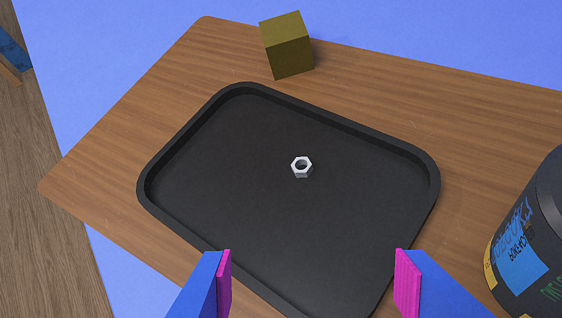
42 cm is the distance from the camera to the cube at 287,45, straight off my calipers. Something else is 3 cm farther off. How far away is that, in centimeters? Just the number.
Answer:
45
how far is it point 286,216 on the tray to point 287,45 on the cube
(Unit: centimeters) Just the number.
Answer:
19.7
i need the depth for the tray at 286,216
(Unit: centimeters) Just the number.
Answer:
34.7
